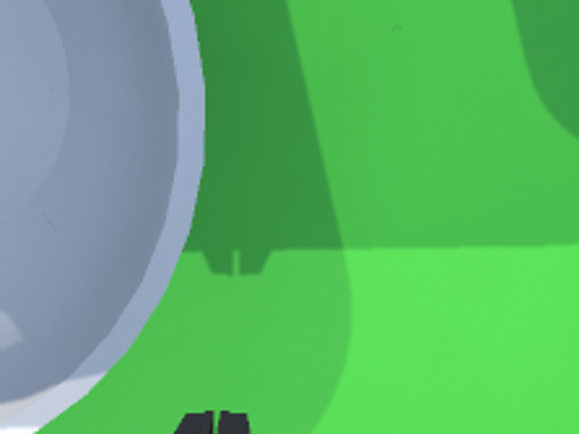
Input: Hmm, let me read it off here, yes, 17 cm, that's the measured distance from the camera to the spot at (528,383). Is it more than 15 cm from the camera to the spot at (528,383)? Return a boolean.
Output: true
